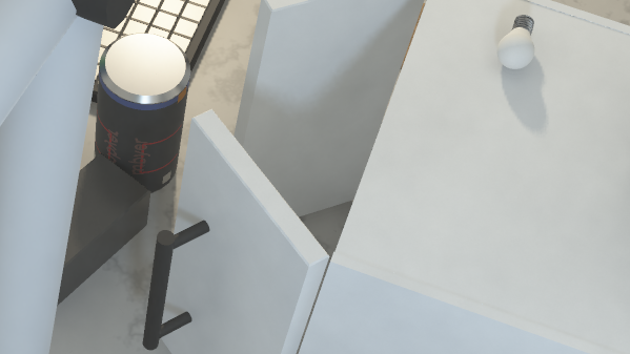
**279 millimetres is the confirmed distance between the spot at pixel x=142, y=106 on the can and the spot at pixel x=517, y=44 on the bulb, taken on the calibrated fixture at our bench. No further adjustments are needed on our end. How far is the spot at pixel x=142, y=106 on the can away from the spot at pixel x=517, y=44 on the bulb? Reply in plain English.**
From the spot at pixel x=142, y=106 on the can to the spot at pixel x=517, y=44 on the bulb it is 279 millimetres.

